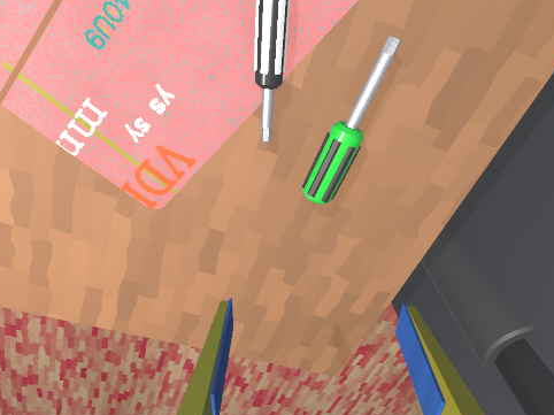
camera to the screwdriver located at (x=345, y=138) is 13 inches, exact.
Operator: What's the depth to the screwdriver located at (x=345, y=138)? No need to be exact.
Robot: 13 inches
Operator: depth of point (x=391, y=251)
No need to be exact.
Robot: 17 inches
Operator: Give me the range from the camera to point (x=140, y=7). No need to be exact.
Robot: 12 inches
